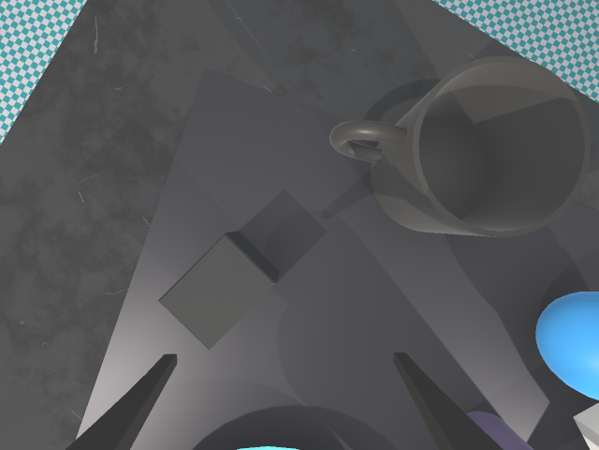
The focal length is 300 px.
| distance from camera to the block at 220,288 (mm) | 179 |
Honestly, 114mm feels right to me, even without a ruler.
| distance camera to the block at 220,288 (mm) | 179 |
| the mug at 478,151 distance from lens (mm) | 221 |
